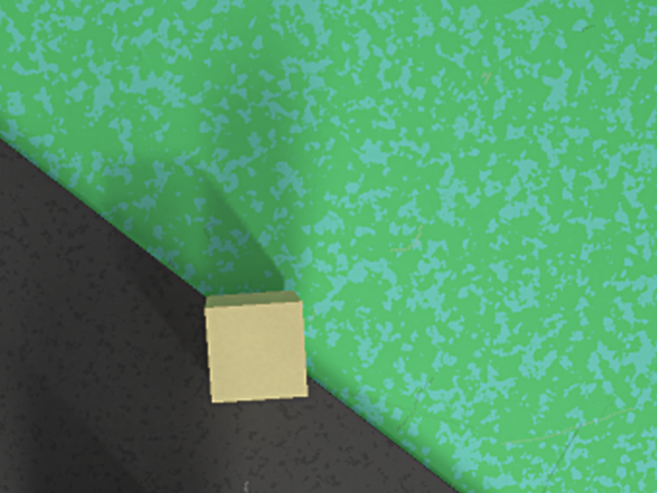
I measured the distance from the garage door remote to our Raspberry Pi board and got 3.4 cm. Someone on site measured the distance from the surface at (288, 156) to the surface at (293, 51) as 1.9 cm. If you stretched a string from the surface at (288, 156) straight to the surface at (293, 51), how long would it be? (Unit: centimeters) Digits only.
1.9
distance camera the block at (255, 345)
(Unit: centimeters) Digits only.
13.9
